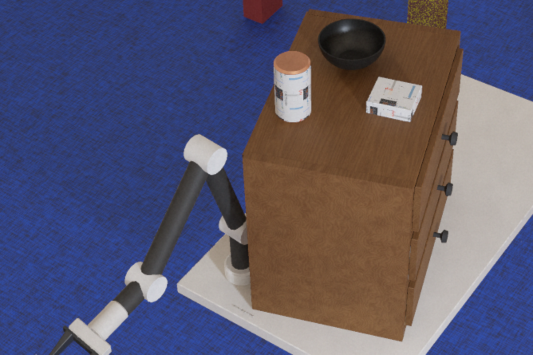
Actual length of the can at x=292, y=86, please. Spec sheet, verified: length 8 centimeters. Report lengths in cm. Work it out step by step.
Actual span ≈ 8.0 cm (your figure)
No estimate is needed, so the answer is 8.0 cm.
